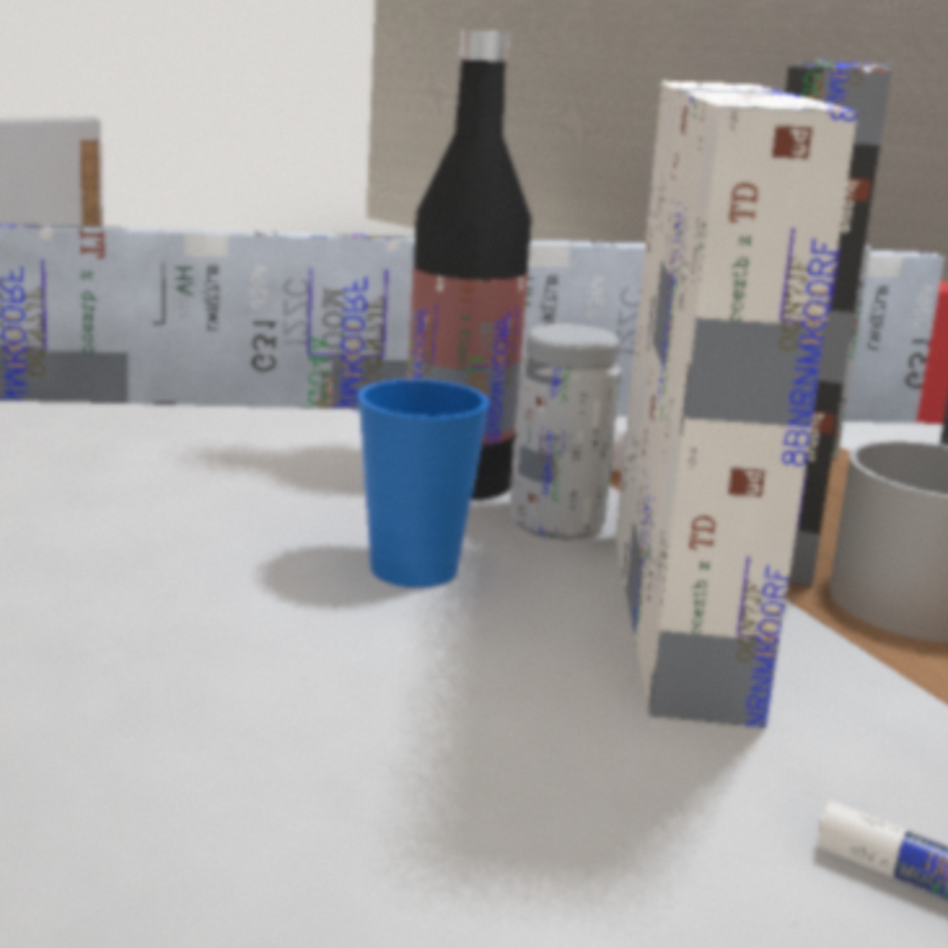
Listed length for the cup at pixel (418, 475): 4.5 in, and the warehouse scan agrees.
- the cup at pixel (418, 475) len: 4.5 in
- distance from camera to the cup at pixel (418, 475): 24.8 in
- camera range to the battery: 17 in
